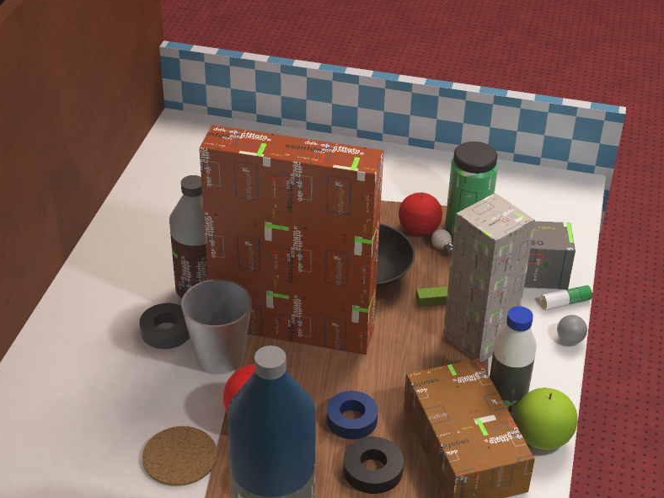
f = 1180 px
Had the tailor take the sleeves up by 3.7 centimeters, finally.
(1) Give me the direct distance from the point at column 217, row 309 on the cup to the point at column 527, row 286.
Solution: 44.4 centimeters
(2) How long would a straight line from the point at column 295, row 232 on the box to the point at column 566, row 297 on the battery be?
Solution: 41.9 centimeters
